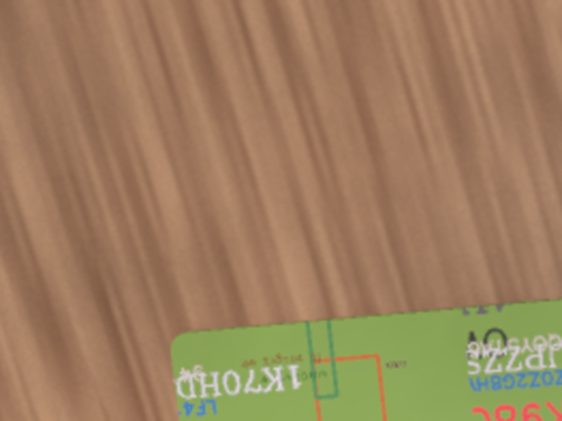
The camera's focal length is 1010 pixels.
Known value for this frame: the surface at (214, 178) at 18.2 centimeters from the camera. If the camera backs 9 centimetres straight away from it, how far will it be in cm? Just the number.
27.2
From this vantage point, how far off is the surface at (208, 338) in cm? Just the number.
18.7
